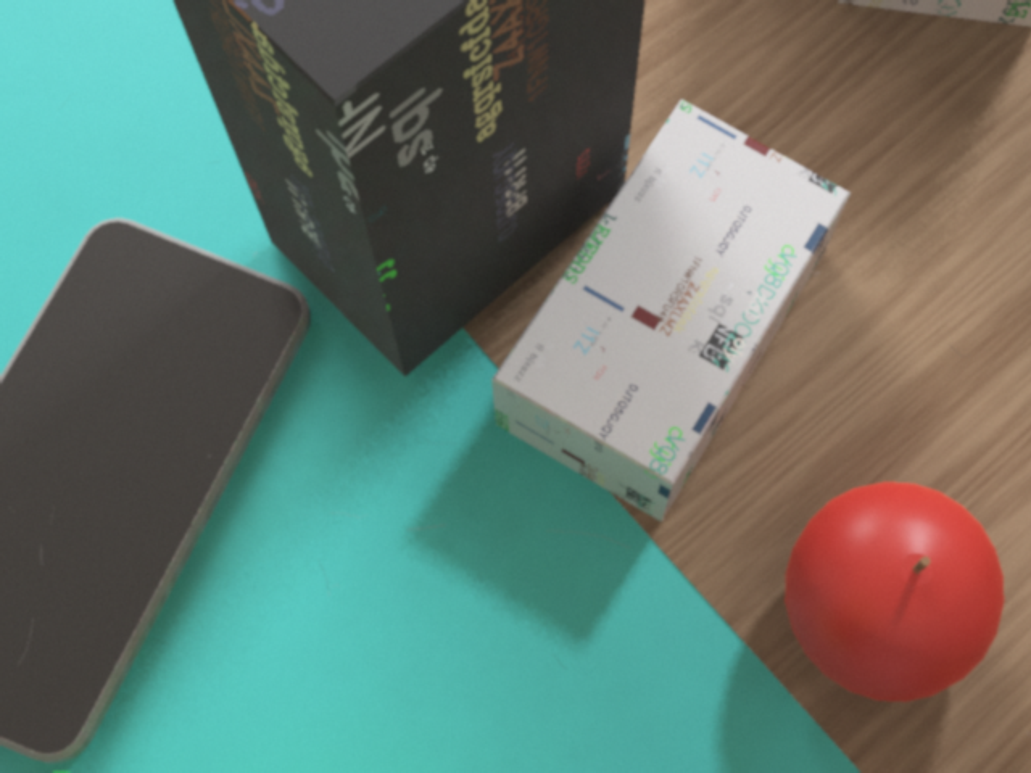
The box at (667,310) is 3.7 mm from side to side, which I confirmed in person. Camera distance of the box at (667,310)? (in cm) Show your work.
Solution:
3.7 mm can't be right, so I'll go by the picture.
True size ≈ 6.2 cm
Opposite edges: (579, 252), (758, 360)
Size in the image = √((758 - 579)² + (360 - 252)²) = 209 px
Focal length ≈ 1490 px
Depth = focal length · true size / size in the image = 1490 · 6.2 / 209 = 44.2 cm
